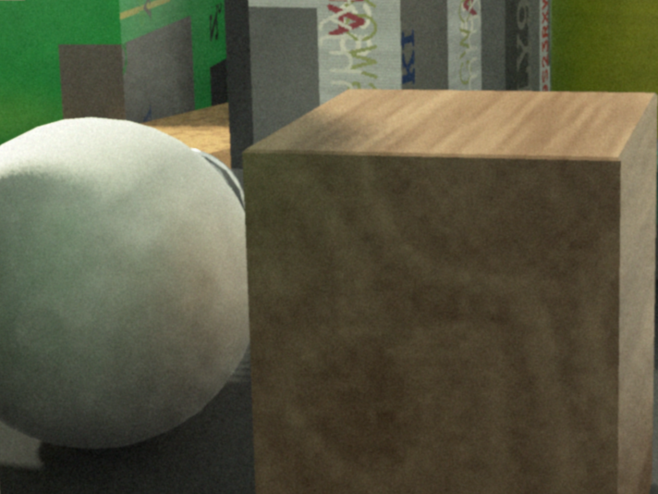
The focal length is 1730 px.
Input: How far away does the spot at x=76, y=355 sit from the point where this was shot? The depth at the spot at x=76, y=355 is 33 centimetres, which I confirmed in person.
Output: 33 centimetres.
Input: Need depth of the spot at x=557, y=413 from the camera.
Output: 26.8 centimetres.
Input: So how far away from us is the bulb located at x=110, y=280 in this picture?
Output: 32.8 centimetres.
